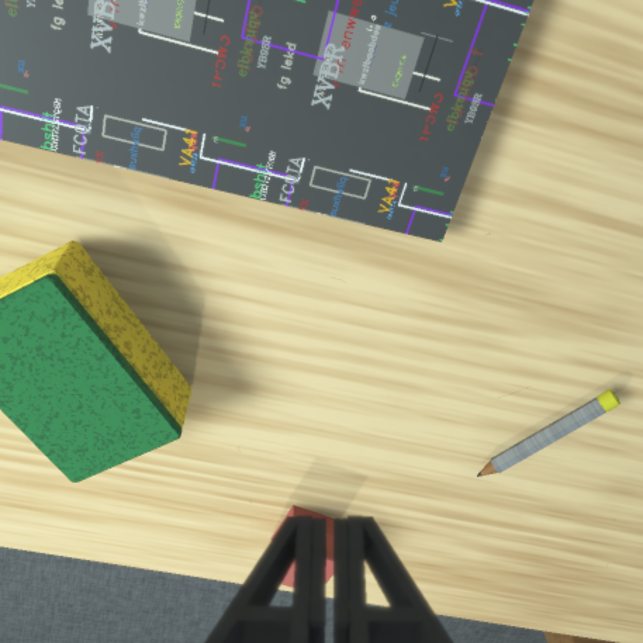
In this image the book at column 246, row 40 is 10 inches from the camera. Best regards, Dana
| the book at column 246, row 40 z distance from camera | 10 inches |
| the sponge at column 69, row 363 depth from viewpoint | 11.8 inches |
